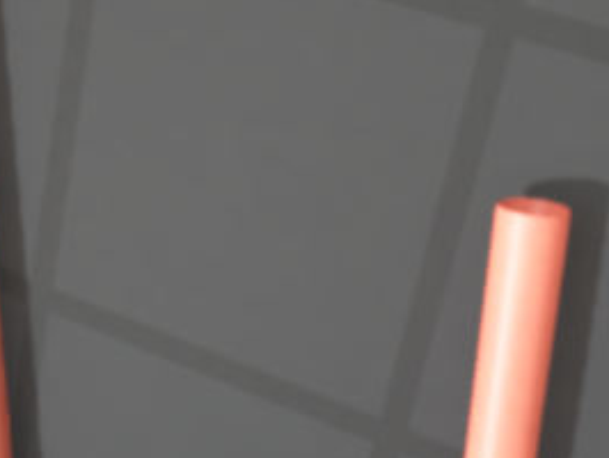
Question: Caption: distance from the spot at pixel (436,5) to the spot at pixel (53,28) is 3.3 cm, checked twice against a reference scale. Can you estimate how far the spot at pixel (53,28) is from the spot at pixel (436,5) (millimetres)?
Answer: 33

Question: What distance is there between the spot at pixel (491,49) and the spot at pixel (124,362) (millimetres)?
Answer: 42

